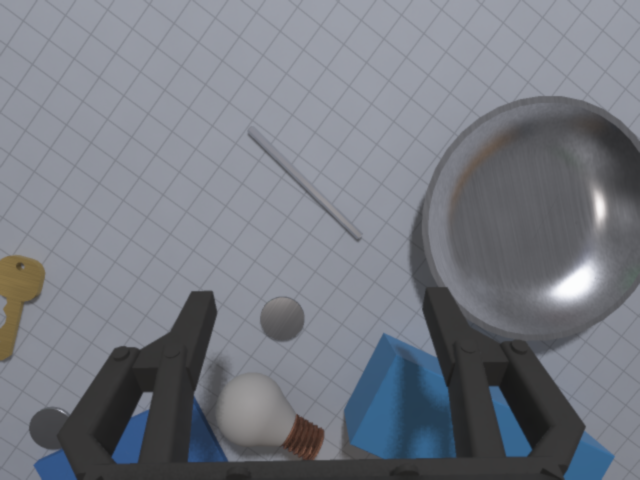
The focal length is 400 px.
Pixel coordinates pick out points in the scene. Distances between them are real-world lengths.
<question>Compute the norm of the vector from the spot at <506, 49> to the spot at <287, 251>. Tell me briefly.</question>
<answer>Around 5.7 inches.</answer>
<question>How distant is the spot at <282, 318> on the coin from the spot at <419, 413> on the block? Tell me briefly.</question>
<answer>About 3.1 inches, straight-line.</answer>
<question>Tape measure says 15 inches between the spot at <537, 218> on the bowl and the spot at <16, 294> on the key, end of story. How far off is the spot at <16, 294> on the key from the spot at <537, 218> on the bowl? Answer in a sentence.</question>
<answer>I get 15 inches.</answer>
